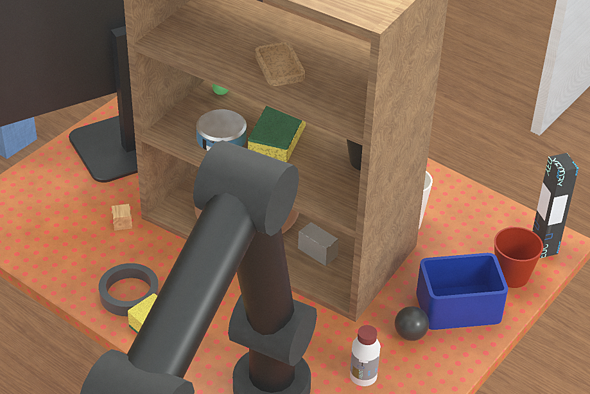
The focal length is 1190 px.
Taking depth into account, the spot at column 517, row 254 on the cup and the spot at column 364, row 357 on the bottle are 1.3 feet apart.
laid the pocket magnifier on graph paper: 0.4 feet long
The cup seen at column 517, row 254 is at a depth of 6.9 feet.
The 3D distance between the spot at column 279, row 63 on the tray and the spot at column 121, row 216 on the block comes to 1.5 feet.
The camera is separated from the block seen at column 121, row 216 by 7 feet.
